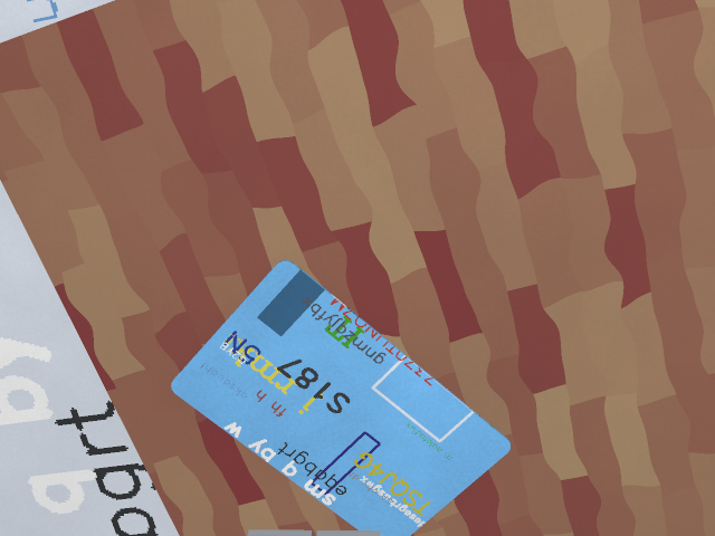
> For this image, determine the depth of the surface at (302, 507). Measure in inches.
About 8.3 inches.
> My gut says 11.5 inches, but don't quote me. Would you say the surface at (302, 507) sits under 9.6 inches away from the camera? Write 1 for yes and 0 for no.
1
